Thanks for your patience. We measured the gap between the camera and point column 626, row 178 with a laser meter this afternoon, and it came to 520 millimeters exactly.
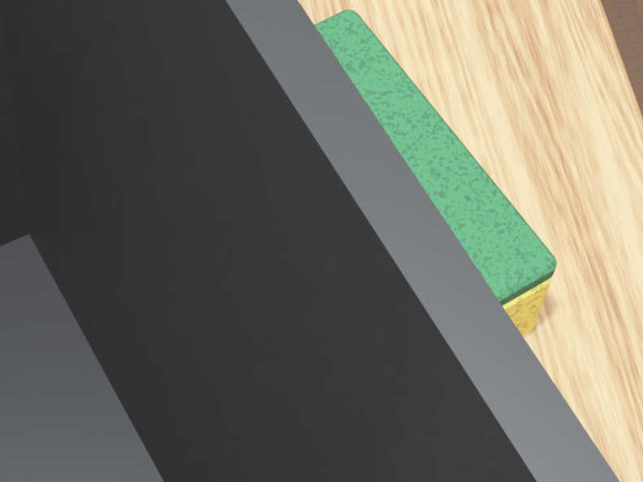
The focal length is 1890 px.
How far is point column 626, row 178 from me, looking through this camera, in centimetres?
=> 52
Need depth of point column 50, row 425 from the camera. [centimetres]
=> 46.8
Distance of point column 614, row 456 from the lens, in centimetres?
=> 47.8
